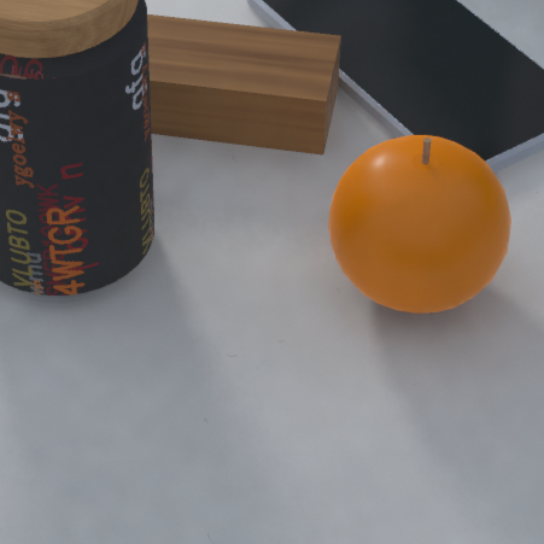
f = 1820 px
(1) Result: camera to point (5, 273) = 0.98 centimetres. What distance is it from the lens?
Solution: That 0.98 centimetres doesn't fit this picture. I'd estimate 65.5 centimetres.
